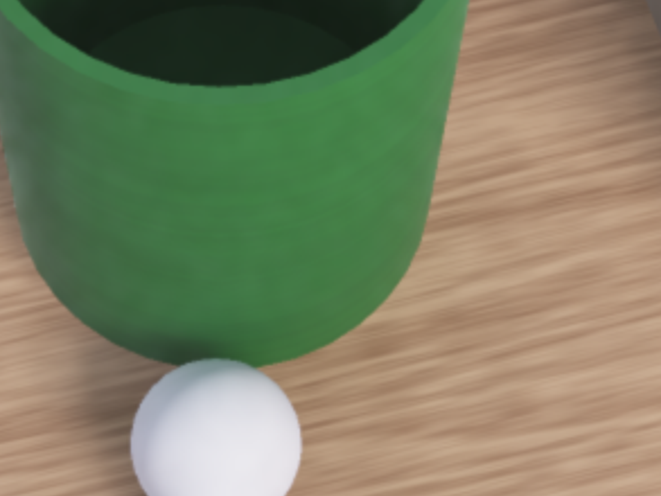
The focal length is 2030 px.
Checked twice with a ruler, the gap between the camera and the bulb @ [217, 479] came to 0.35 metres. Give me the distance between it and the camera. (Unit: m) 0.35 metres
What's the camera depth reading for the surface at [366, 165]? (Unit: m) 0.331 metres
